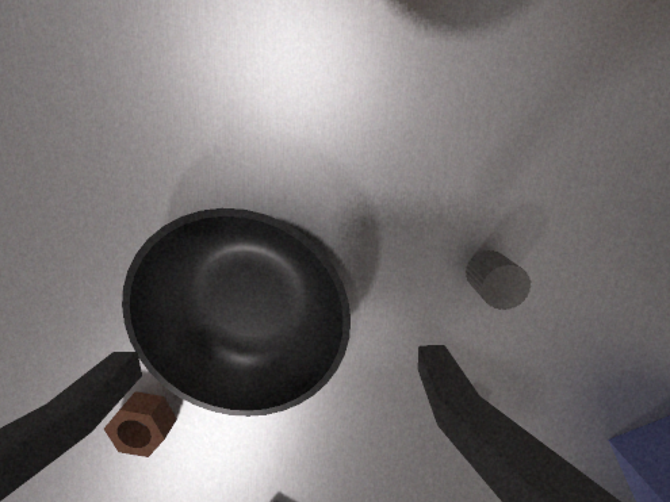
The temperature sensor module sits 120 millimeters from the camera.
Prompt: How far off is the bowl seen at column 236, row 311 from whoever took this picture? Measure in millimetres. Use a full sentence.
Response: The distance from the camera to the bowl seen at column 236, row 311 is 164mm.

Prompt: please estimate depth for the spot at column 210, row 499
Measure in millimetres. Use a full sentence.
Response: The spot at column 210, row 499 has a depth from the camera of 201mm.

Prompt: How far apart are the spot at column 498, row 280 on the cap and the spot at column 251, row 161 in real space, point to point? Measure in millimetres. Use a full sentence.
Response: As the crow flies, the spot at column 498, row 280 on the cap to the spot at column 251, row 161 is 110mm.

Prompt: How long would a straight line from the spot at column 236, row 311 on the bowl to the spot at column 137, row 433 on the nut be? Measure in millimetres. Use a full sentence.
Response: As the crow flies, the spot at column 236, row 311 on the bowl to the spot at column 137, row 433 on the nut is 88mm.

